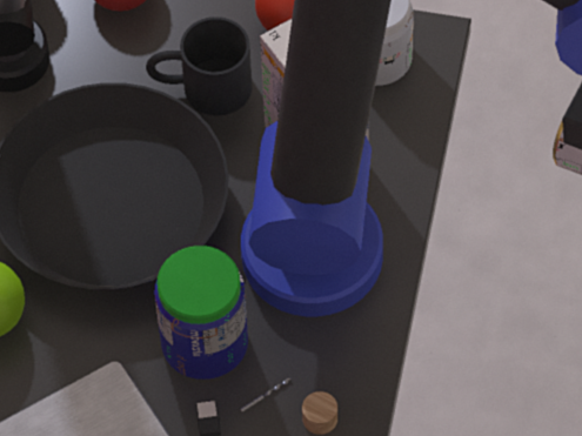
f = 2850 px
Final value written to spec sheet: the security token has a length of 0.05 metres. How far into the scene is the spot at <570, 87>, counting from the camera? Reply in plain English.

Close to 4 metres.

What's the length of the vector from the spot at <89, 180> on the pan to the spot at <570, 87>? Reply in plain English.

1.28 metres

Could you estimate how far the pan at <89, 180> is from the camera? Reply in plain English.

2.88 metres or so.

